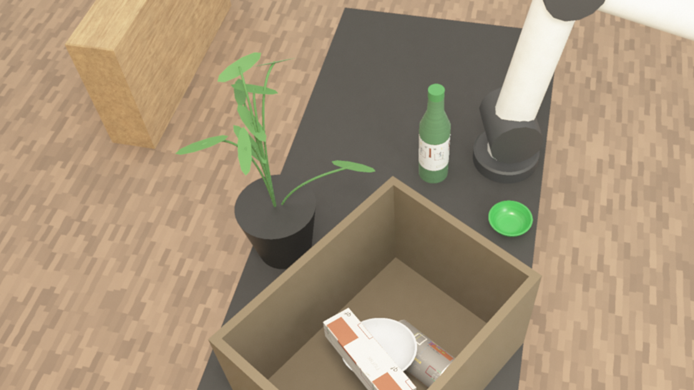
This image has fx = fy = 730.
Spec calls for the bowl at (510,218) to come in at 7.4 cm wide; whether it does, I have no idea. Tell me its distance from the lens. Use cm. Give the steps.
Real size ≈ 8.3 cm
Edge pixels: (488, 219), (532, 219)
Apparent size = 532 − 488 = 44 px
Depth = focal length × real size / apparent size = 730 × 8.3 / 44 = 137.7 cm
